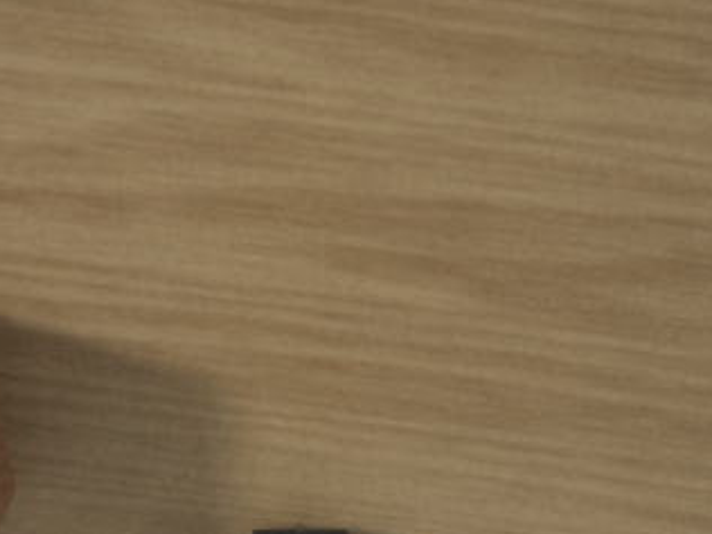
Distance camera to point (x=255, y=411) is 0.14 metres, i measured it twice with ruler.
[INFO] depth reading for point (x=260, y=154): 0.12 metres
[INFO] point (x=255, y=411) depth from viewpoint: 0.14 metres
